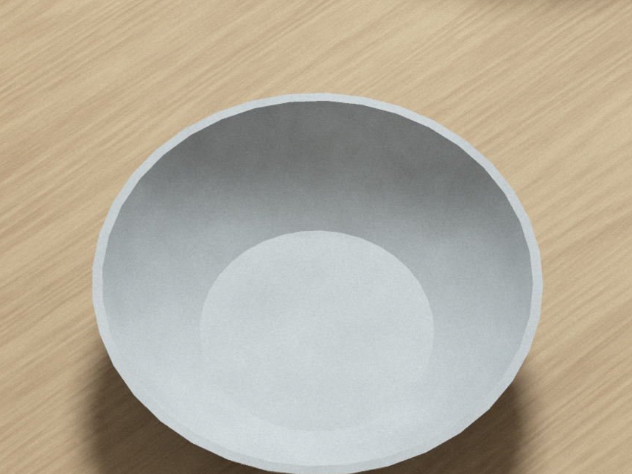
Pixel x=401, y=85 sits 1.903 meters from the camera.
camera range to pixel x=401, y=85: 1.903 meters
